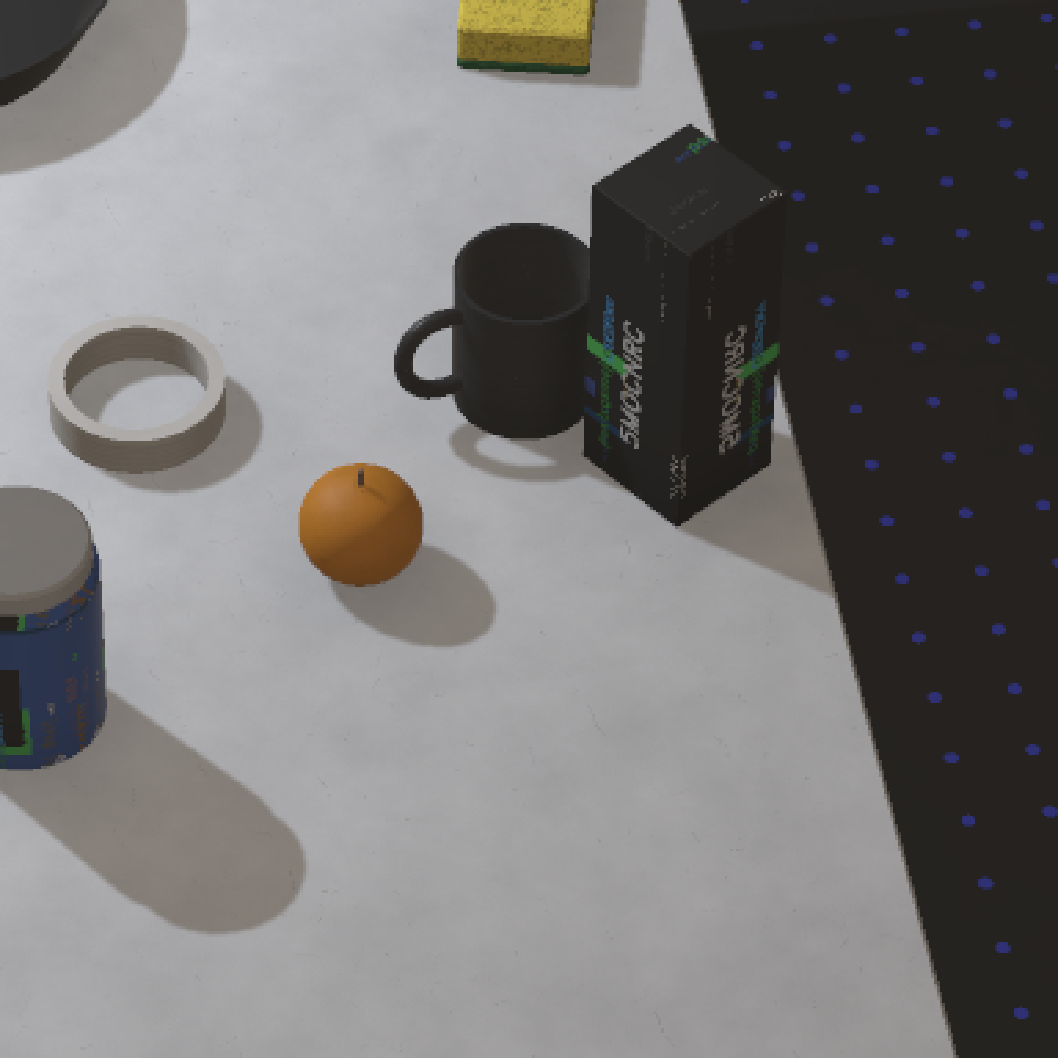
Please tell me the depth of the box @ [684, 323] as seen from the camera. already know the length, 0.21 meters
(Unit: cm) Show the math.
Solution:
Physical span ≈ 21.0 cm (given)
Edges: (669, 521), (694, 125)
Apparent span = √((694 − 669)² + (521 − 125)²) = 397 px
Focal length ≈ 6230 px
Depth = focal length × physical span ÷ apparent span = 6230 × 21.0 ÷ 397 = 329.5 cm
